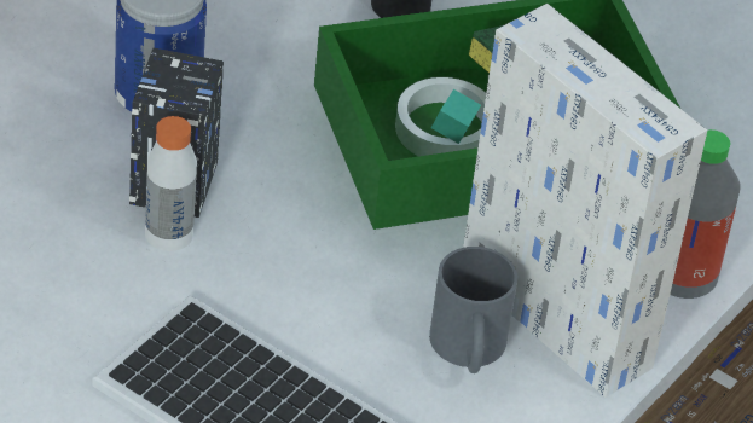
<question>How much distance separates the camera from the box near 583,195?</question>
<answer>The z-distance from the camera to the box near 583,195 is 2.32 m.</answer>
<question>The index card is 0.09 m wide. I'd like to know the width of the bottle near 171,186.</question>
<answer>Edge to edge, the bottle near 171,186 spans 0.04 m.</answer>
